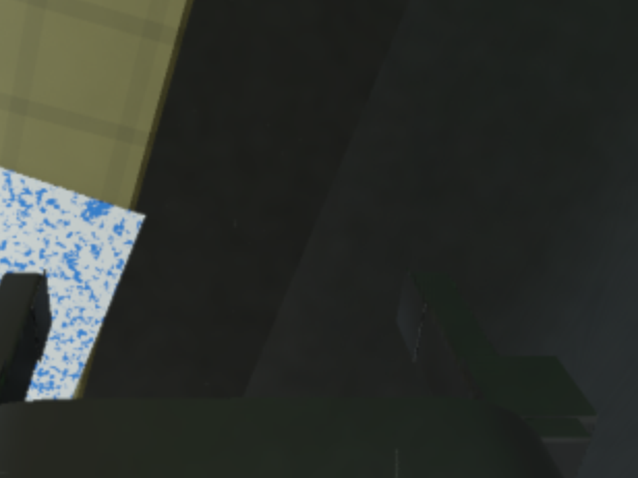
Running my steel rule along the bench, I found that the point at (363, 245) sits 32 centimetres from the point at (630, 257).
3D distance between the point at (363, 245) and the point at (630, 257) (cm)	32
